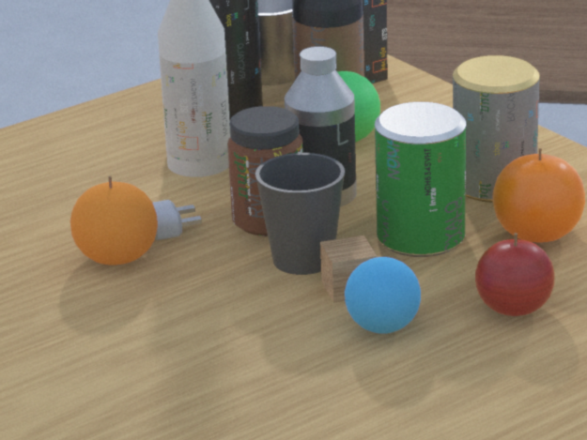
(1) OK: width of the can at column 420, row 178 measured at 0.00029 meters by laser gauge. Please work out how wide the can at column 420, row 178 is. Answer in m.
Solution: Roughly 0.07 meters. The 0.00029 meters figure must have the wrong number or unit.
